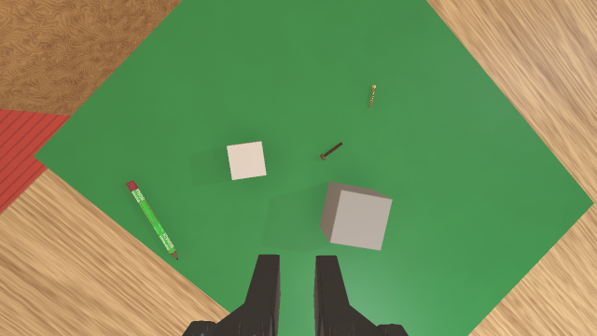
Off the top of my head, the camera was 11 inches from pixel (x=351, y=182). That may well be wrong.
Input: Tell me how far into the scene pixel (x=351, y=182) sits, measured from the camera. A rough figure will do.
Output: 14 inches
